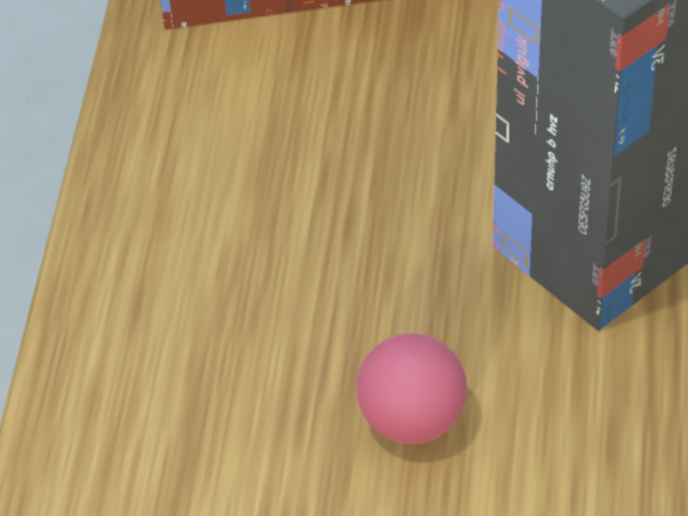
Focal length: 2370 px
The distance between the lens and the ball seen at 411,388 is 831 millimeters.
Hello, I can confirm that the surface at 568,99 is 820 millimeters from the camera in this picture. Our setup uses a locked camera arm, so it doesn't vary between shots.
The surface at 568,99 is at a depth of 820 millimeters.
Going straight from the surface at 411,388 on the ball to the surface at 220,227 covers 135 millimeters.
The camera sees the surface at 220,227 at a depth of 932 millimeters.
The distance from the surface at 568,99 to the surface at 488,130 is 143 millimeters.
